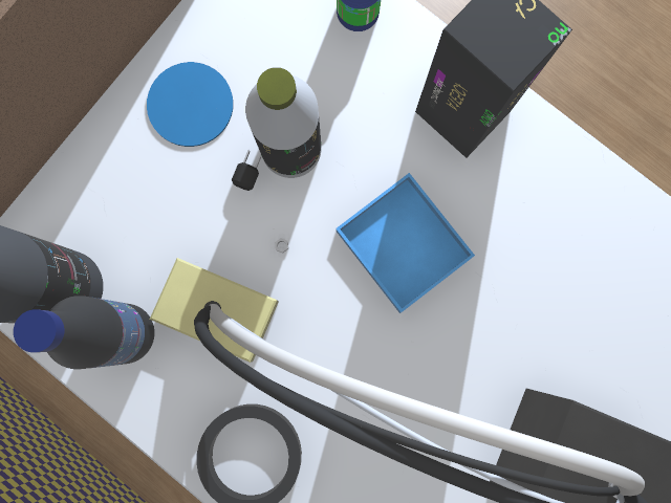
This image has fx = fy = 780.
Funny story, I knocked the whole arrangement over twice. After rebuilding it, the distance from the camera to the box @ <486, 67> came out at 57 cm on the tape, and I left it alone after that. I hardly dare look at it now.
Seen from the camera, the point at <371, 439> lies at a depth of 51 cm.
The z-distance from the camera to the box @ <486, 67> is 57 cm.
